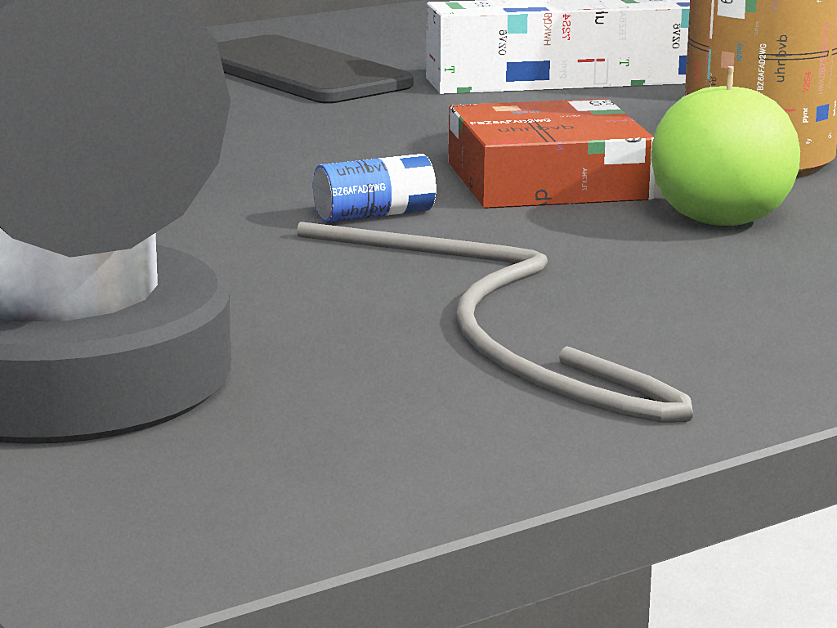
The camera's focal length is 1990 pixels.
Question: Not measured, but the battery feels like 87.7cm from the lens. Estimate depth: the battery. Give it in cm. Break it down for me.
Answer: Physical size: about 2.6 cm
Edge pixels: (371, 159), (377, 216)
Apparent size = sqrt((377 - 371)^2 + (216 - 159)^2) = 57 px
Depth = focal length * physical size / apparent size = 1990 * 2.6 / 57 = 90.8 cm
